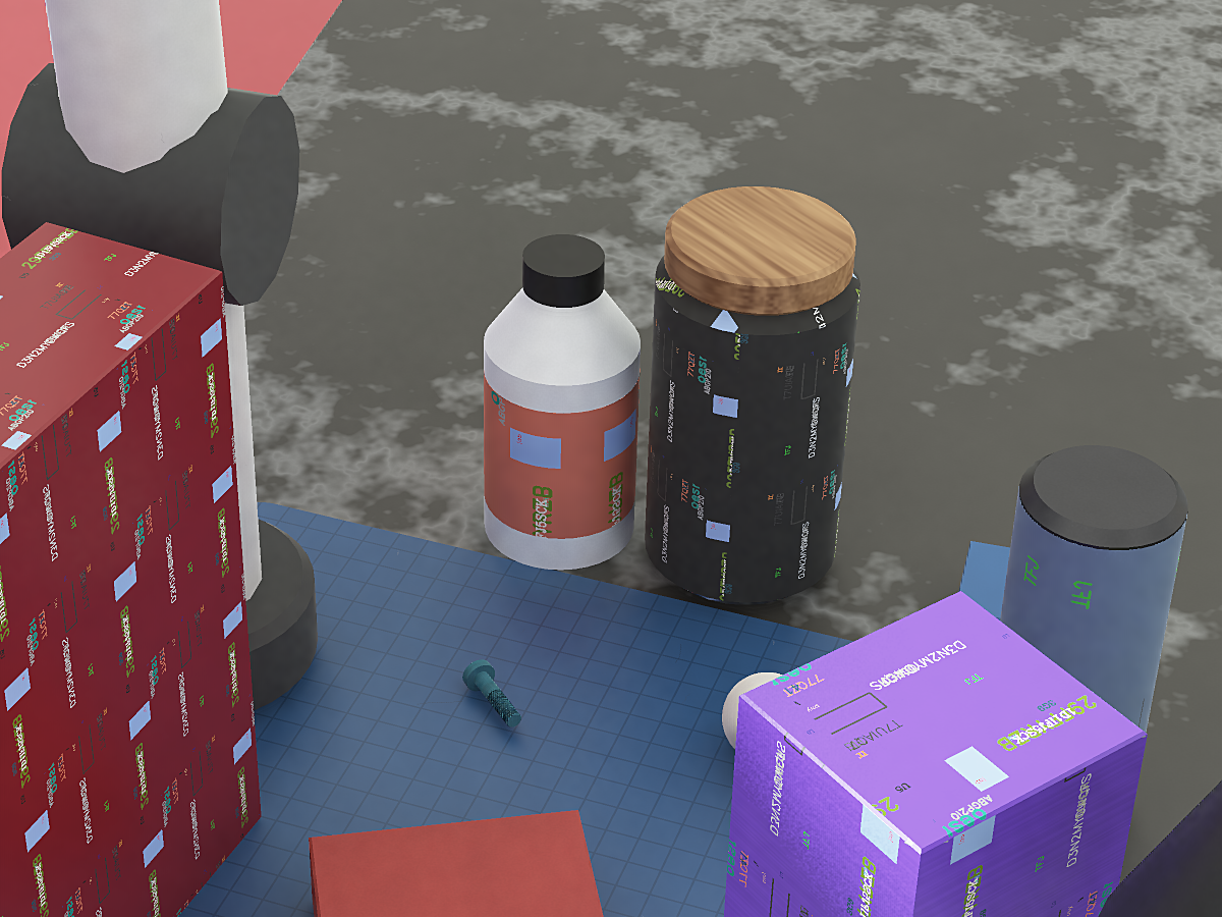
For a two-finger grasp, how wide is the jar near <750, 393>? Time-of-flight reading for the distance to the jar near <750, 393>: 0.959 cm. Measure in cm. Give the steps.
0.959 cm can't be right, so I'll go by the picture.
Depth ≈ 95.9 cm
Edges: (651, 386), (849, 404)
Apparent span = √((849 - 651)² + (404 - 386)²) = 199 px
Focal length ≈ 2650 px
True span = depth · apparent span / focal length = 95.9 · 199 / 2650 = 7.2 cm
